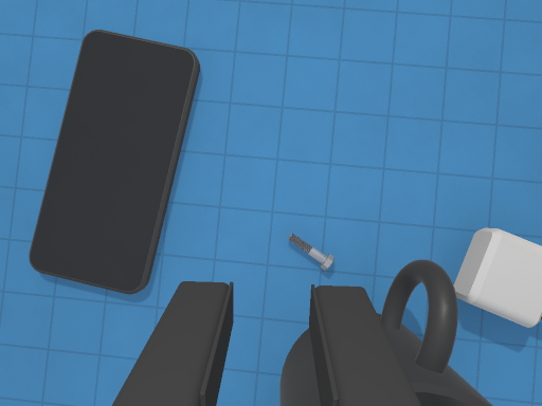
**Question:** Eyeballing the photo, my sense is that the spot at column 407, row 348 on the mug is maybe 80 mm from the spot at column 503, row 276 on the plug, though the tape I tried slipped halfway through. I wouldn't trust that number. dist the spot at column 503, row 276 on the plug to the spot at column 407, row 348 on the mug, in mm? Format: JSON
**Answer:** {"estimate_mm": 69}

